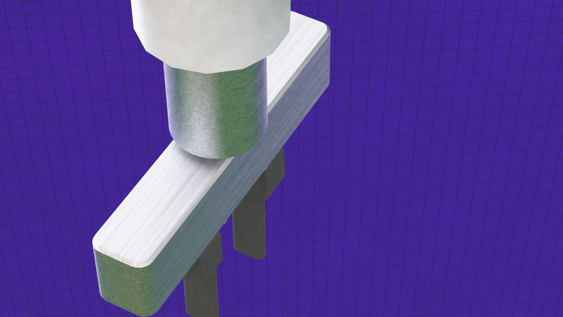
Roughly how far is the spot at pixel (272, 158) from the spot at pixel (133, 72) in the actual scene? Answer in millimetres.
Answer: 297 mm
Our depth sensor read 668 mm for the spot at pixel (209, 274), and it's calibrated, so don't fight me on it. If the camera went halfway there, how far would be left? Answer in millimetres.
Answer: 334 mm
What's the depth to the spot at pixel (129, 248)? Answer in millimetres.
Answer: 604 mm
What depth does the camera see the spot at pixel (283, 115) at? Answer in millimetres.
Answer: 670 mm
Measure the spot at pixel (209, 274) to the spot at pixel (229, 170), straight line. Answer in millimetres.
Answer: 54 mm
